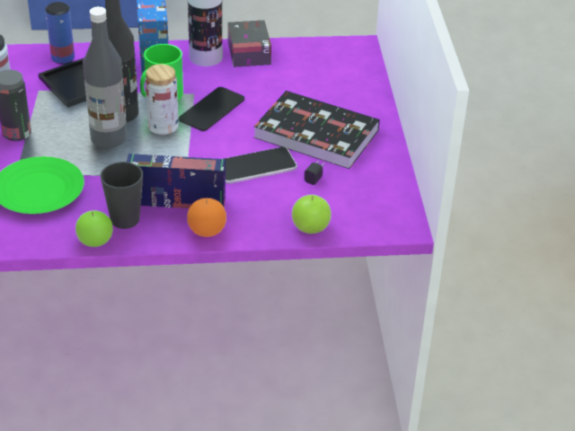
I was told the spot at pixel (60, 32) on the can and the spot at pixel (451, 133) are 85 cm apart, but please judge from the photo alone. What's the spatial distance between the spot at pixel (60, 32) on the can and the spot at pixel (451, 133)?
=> Approximately 99 cm.
